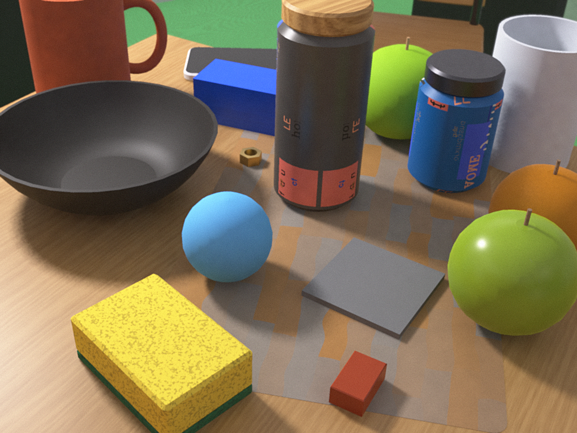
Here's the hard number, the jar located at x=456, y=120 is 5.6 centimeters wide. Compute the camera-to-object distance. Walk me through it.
Real size = 5.6 cm (your figure)
Edge pixels: (415, 113), (496, 128)
Size in pixels = sqrt((496 - 415)^2 + (128 - 113)^2) = 82 px
Focal length: about 720 px
Distance from the camera = focal length * real size / size in pixels = 720 * 5.6 / 82 = 49.2 cm
